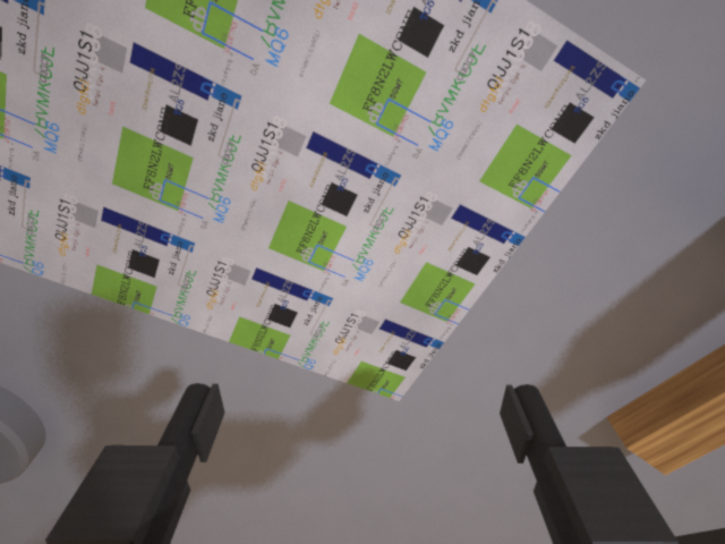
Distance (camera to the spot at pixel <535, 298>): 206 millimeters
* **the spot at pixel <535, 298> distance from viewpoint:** 206 millimeters
